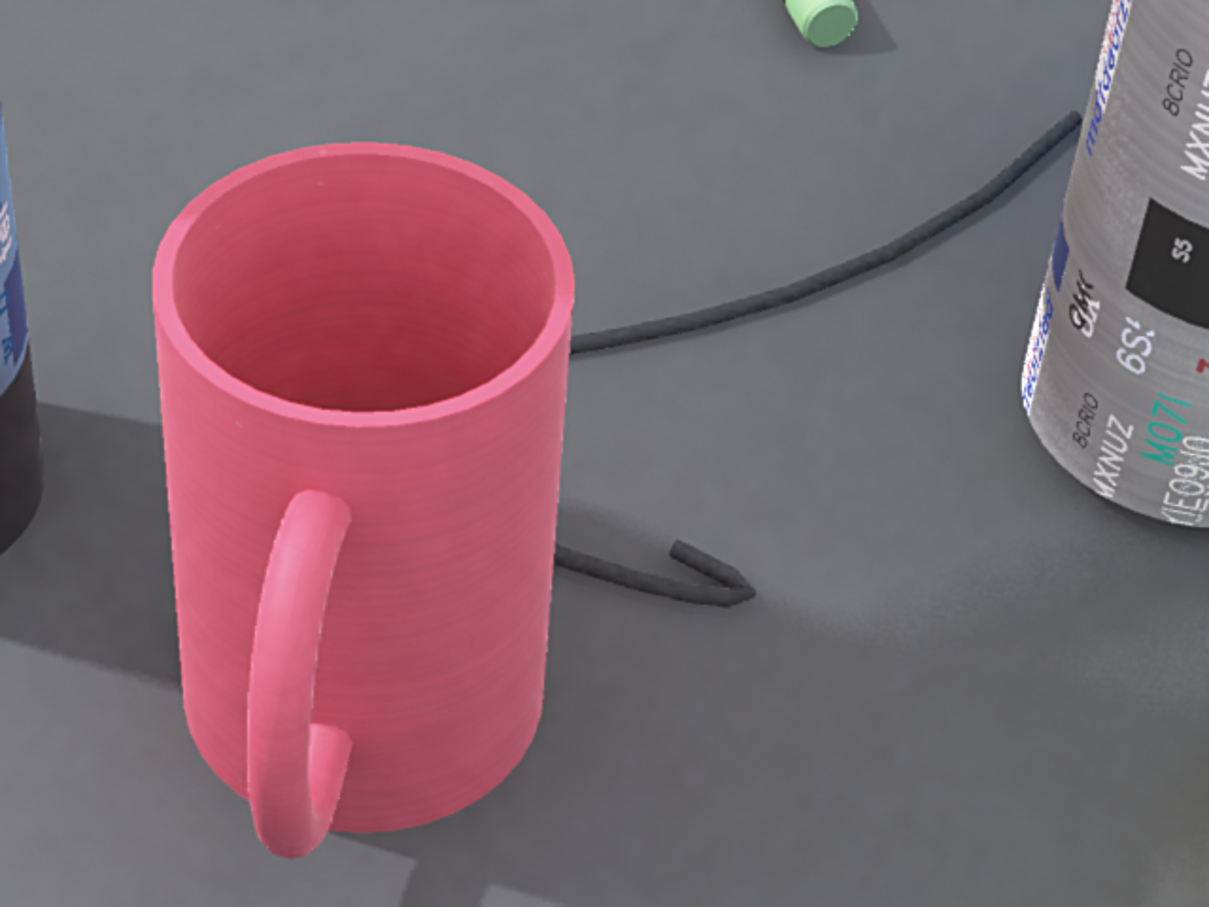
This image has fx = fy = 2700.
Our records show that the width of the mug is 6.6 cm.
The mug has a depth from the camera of 43 cm.
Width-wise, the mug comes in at 6.6 cm.
